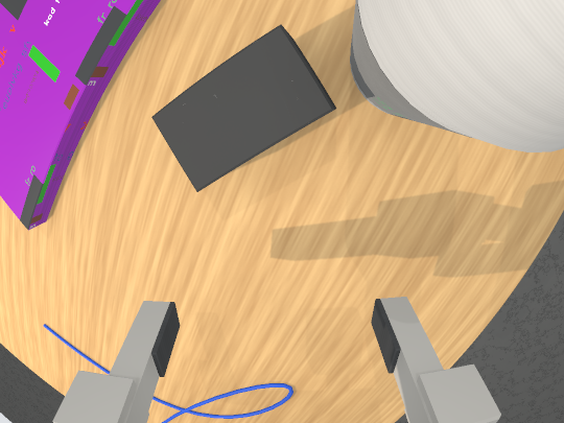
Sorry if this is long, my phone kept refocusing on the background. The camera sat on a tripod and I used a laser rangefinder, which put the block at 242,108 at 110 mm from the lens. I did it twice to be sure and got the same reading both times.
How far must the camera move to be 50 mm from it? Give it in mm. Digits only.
60
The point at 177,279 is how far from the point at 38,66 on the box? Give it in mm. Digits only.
137
